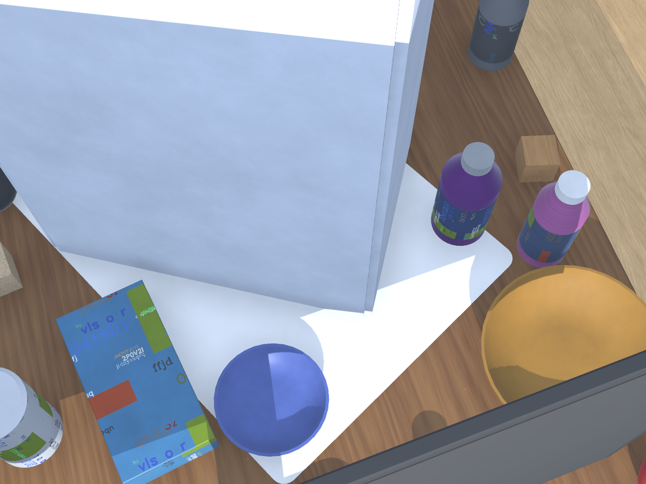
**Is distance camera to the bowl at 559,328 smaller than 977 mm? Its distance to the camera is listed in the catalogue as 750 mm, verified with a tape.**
yes

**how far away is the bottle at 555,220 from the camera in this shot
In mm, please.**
702 mm from the camera.

